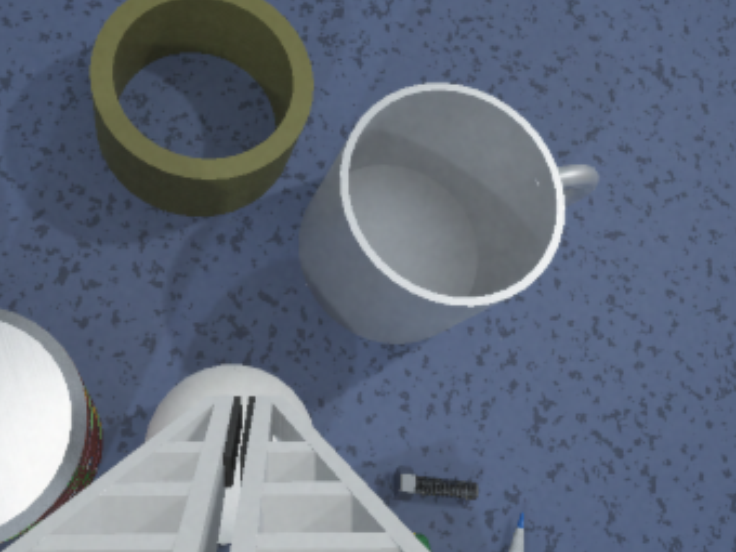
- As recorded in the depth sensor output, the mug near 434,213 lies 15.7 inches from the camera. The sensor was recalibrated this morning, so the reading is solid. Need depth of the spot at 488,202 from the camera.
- approximately 15 inches
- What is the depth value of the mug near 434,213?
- 15.7 inches
